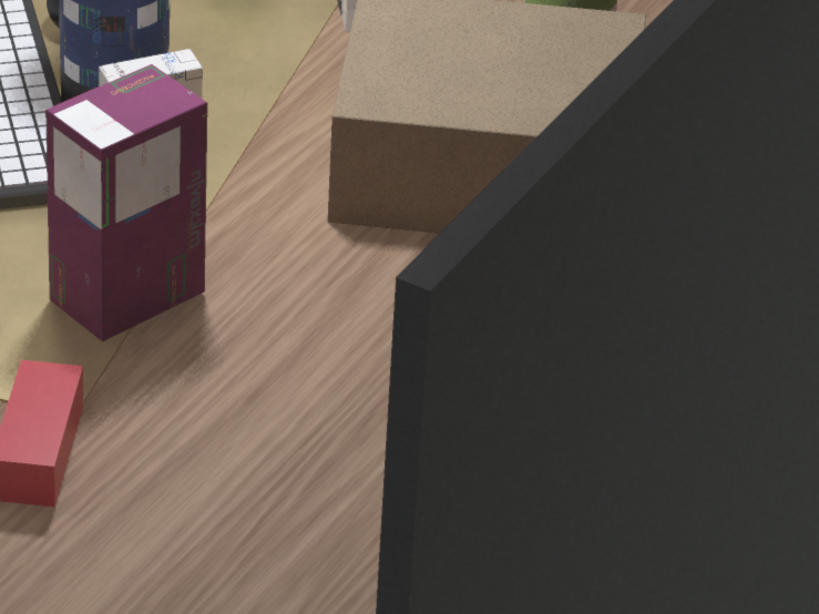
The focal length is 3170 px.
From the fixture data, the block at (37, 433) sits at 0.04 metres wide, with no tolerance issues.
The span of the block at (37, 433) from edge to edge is 0.04 metres.
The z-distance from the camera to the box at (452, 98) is 1.88 metres.
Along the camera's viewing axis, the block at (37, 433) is 1.69 metres out.
